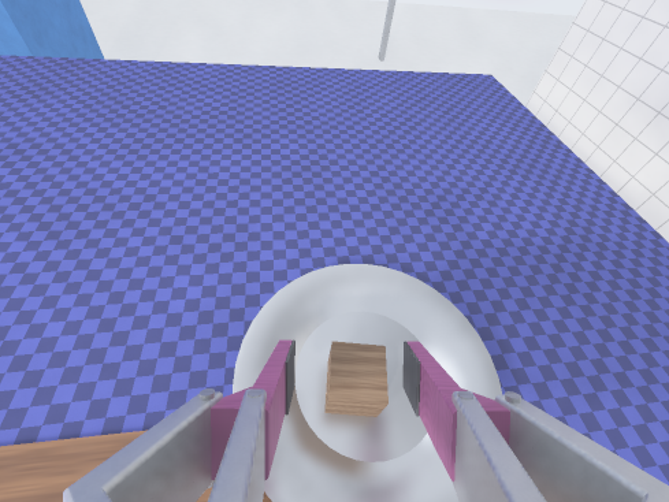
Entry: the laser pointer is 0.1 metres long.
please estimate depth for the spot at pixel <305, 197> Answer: Estimated at 0.307 metres.
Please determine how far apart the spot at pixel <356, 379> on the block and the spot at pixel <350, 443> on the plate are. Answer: ~0.039 metres
